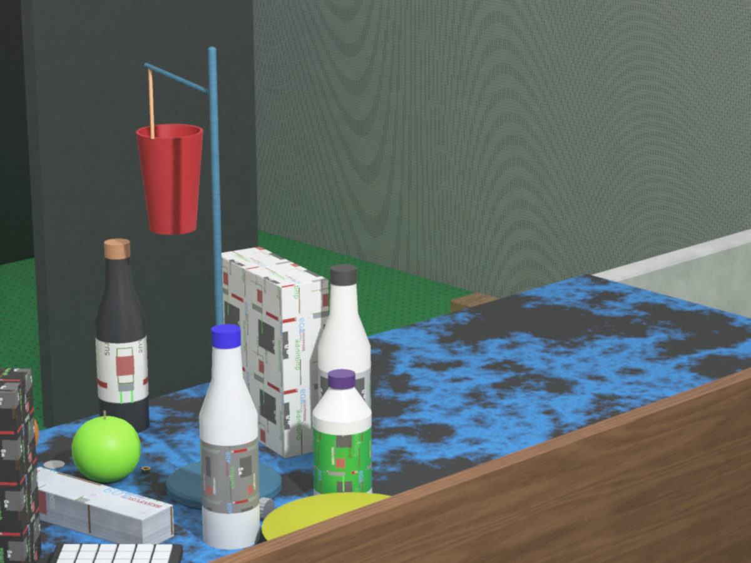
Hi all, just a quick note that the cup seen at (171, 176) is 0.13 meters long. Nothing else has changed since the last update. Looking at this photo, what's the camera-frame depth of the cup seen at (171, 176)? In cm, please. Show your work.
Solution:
Physical span = 13.0 cm (as stated)
Opposite edges: (169, 124), (169, 234)
Span in the image = 234 - 124 = 110 px
Focal length ~ 2070 px
Distance = focal length * physical span / span in the image = 2070 * 13.0 / 110 = 244.6 cm
